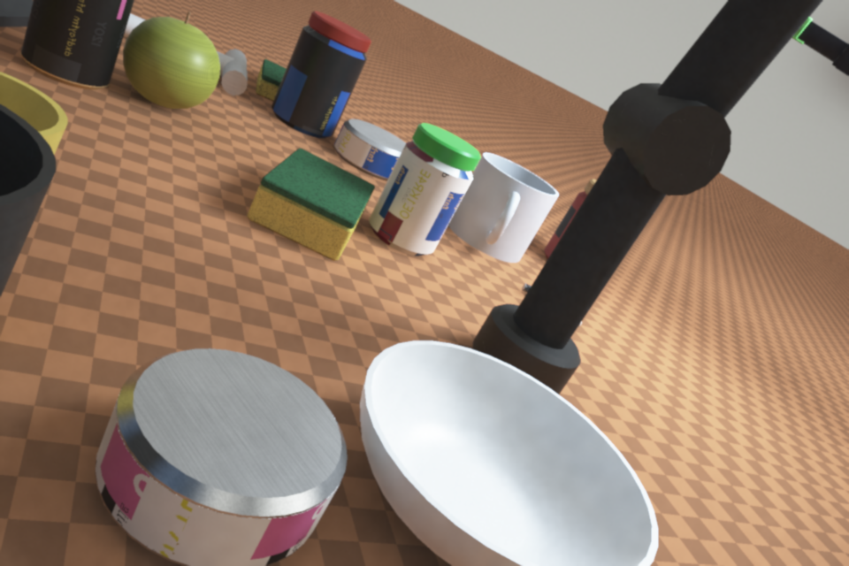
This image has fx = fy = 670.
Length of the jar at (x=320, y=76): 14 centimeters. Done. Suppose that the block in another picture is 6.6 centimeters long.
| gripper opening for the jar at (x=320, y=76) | 8.2 centimeters. |
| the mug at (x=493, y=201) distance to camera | 75.2 centimeters. |
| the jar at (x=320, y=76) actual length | 14 centimeters. |
